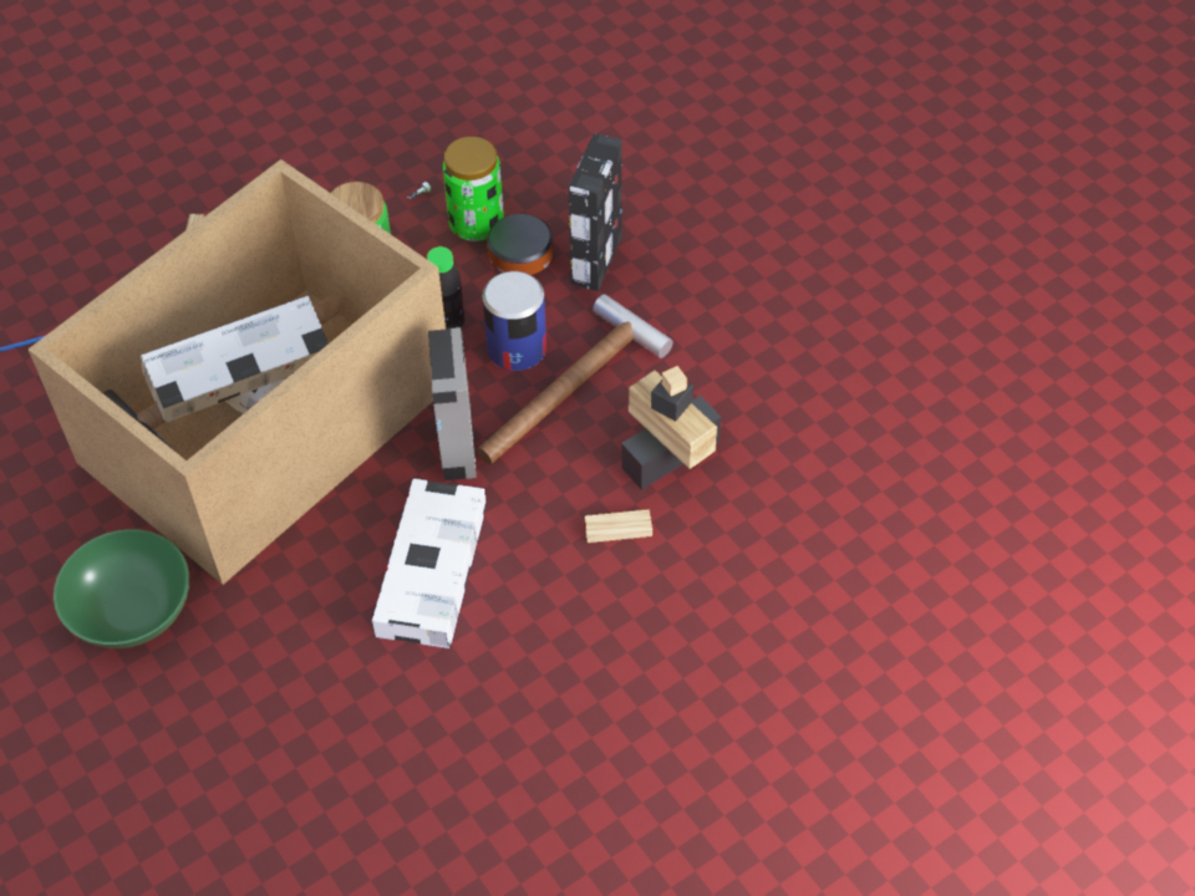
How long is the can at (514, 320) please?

12 centimeters

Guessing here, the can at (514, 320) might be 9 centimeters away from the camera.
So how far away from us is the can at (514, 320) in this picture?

215 centimeters

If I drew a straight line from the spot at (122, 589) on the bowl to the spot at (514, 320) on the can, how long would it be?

55 centimeters

